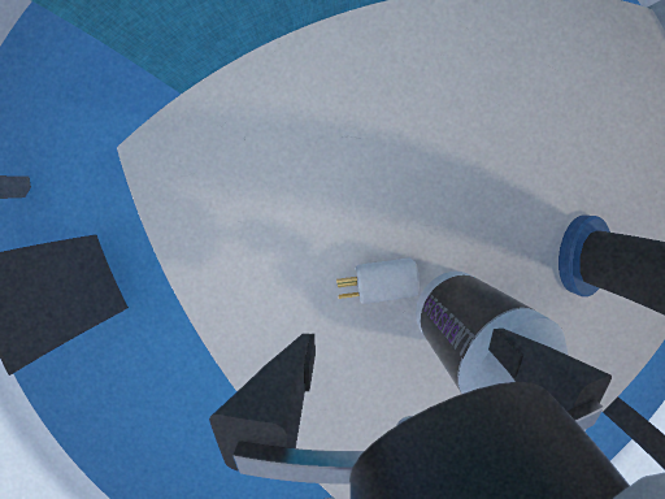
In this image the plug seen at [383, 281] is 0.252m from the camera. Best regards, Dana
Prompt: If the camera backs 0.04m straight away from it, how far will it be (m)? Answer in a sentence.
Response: Going by the figure you gave, it's 0.292m.

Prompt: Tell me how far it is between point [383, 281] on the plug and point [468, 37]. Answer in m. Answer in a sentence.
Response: I get 0.321m.

